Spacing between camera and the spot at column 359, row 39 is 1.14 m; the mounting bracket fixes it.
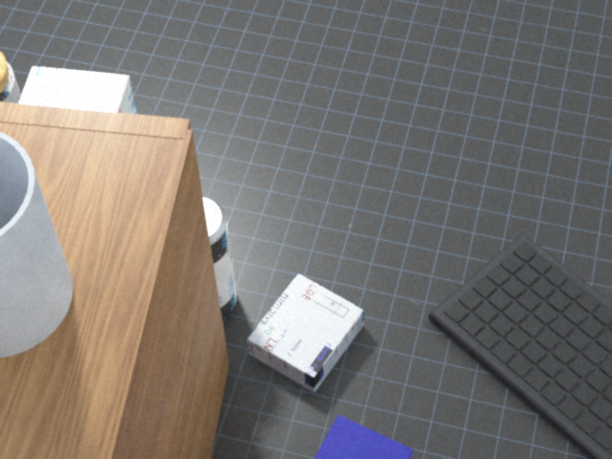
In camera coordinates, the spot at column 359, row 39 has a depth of 1.14 m.
